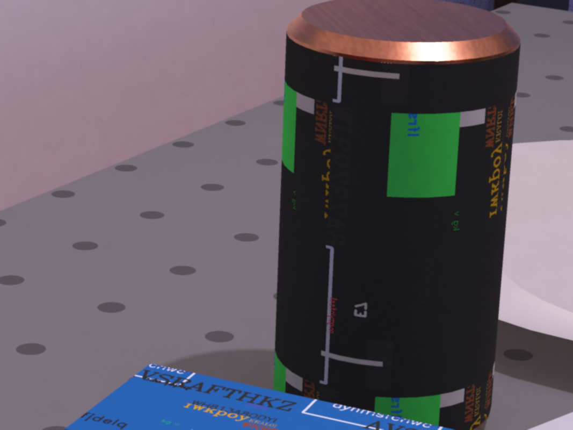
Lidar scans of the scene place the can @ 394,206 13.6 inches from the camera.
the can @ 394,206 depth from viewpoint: 13.6 inches
